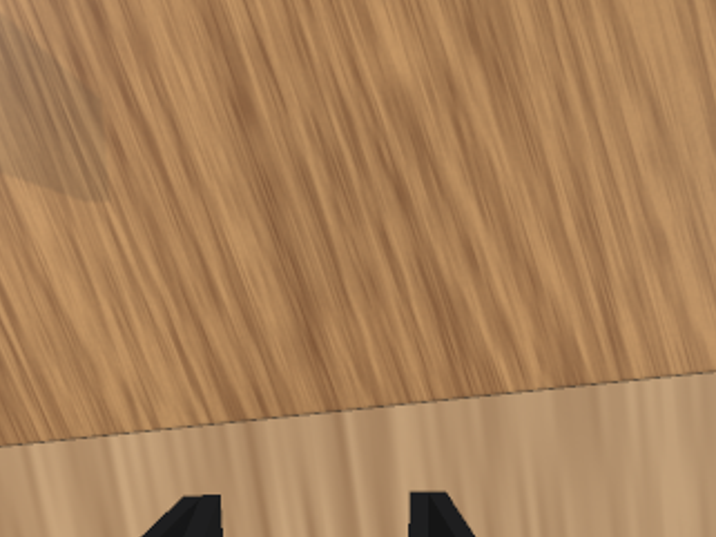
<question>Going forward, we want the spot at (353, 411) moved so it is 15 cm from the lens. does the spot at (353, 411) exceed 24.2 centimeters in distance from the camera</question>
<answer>no</answer>
